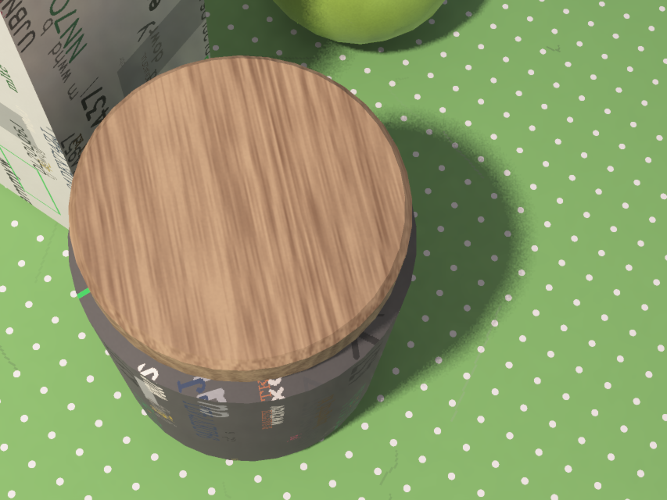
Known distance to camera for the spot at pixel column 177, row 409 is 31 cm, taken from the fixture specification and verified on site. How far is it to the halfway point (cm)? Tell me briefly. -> That would be 15.5 cm.
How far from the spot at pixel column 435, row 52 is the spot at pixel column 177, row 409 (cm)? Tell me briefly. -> I get 22.8 cm.
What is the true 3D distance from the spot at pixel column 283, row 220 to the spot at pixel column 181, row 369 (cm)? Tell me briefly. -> 5 cm
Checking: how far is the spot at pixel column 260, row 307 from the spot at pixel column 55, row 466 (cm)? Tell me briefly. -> 16.1 cm
